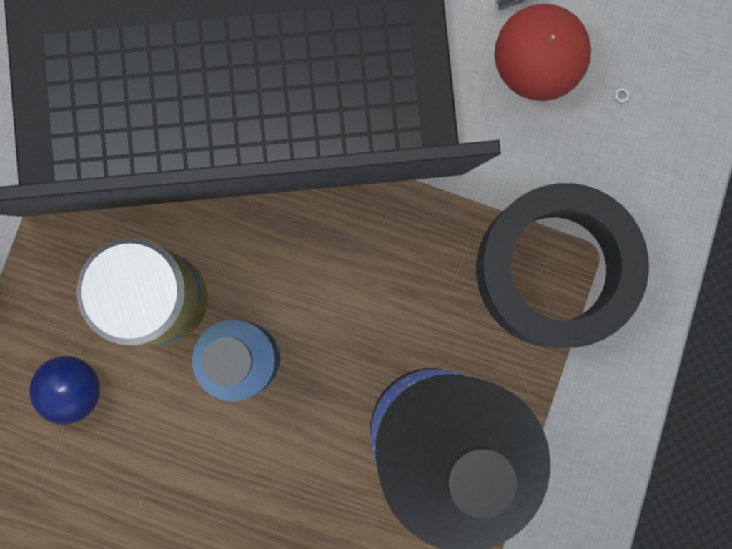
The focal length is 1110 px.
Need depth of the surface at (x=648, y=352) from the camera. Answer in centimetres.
80.7 centimeters
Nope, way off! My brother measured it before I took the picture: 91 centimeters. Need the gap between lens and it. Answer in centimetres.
91 centimeters
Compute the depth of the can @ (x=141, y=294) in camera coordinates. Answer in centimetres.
76.7 centimeters
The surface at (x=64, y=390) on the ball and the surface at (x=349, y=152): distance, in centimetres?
29 centimeters
